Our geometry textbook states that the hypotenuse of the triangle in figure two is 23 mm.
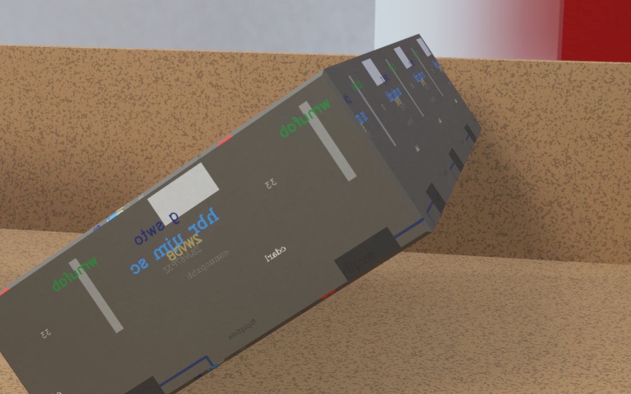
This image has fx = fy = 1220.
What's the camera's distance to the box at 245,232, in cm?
23.8

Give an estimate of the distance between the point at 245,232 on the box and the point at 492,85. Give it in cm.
21.9

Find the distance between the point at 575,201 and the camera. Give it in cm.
43.9

